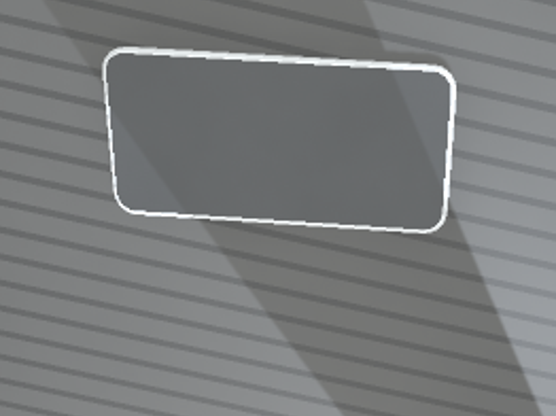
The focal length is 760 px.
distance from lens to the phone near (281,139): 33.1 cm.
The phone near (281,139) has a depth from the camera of 33.1 cm.
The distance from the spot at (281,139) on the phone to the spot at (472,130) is 8.1 cm.
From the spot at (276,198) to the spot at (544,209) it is 11.7 cm.
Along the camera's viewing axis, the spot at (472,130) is 32.1 cm out.
